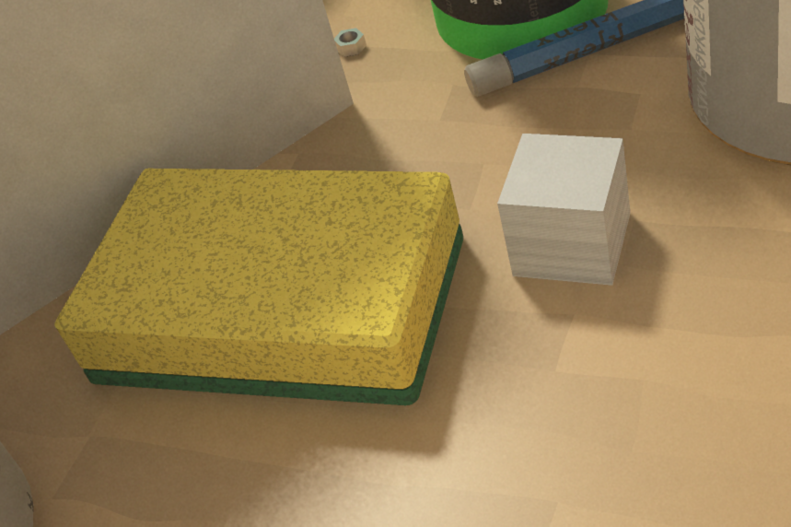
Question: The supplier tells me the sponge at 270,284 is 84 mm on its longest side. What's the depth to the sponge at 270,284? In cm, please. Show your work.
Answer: Real span ≈ 8.4 cm, as given
Endpoints: (88, 266), (449, 290)
Span in pixels = √((449 - 88)² + (290 - 266)²) = 362 px
Focal length ≈ 1170 px
Depth = focal length · real span / span in pixels = 1170 · 8.4 / 362 = 27.1 cm
